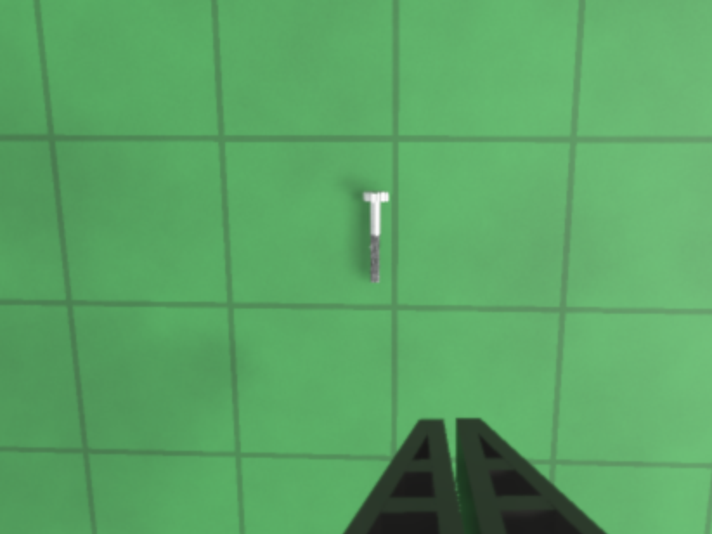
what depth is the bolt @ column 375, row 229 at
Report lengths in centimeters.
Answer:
18.7 cm.
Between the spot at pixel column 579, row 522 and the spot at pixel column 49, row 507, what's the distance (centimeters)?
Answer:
19.6 cm.
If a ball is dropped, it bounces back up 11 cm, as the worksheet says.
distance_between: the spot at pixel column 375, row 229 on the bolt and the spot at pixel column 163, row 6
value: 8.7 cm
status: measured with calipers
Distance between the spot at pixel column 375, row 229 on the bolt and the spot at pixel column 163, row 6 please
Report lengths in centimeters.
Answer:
8.7 cm.
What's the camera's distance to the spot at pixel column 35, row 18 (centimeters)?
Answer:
18.6 cm.
